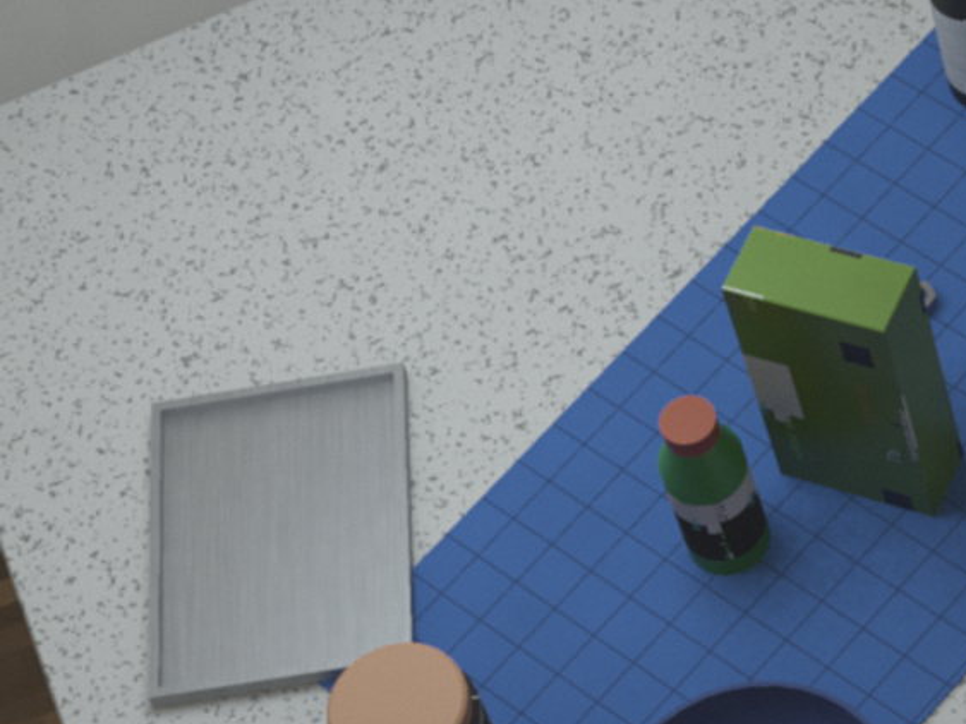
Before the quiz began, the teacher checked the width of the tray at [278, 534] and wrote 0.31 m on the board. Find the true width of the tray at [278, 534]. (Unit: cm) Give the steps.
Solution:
Real size ≈ 31.0 cm (your figure)
So the width is 31.0 cm.
